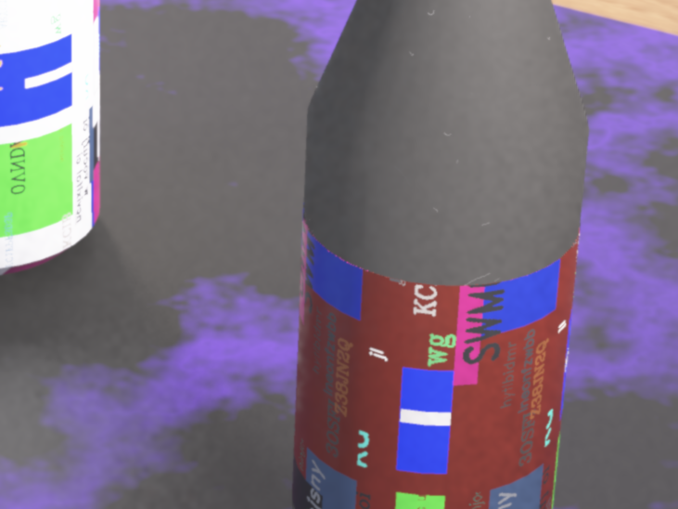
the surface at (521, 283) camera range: 23 inches
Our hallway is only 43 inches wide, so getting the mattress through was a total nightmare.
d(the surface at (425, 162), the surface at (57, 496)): 7 inches
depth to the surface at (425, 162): 22 inches
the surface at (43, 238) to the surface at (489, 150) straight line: 10 inches
